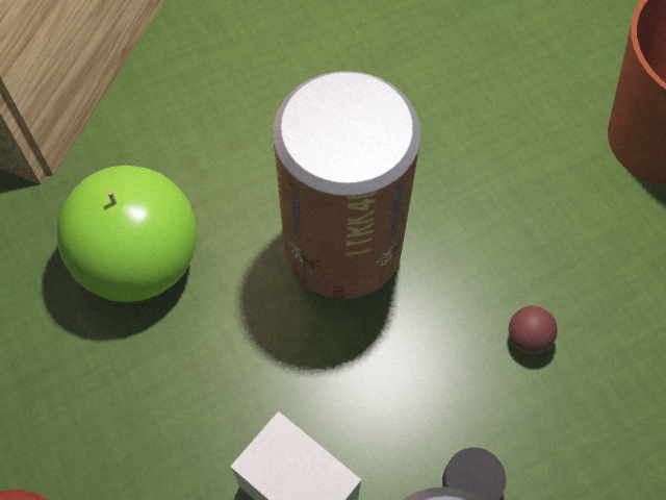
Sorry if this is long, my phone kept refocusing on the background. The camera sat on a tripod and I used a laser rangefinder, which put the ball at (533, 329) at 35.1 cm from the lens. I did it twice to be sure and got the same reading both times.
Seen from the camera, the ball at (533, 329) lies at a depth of 35.1 cm.
